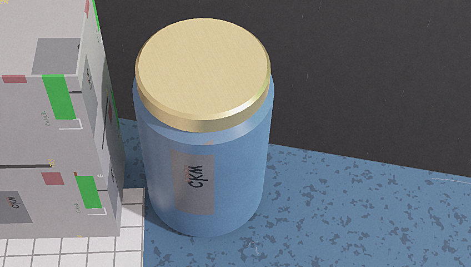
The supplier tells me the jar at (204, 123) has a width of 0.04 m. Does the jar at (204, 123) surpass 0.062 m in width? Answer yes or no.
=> No
